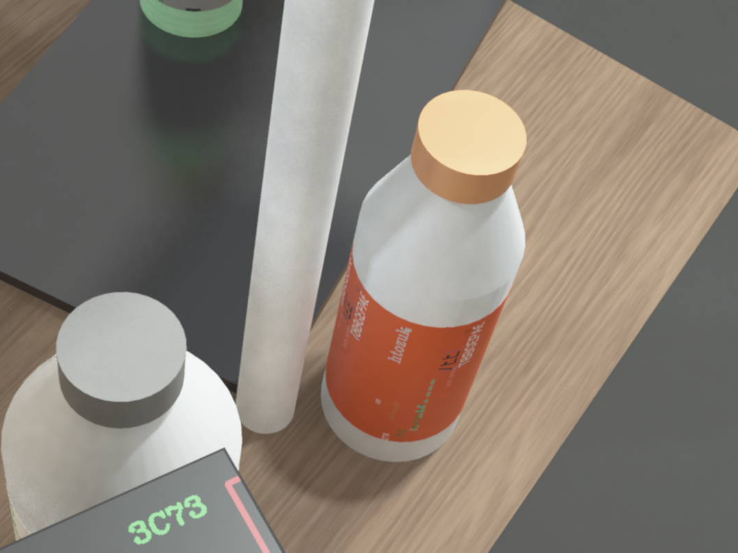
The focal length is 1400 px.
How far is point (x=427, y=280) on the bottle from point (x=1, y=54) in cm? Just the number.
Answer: 25.3
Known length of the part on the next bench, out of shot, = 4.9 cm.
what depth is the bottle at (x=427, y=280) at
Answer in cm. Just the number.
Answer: 40.1
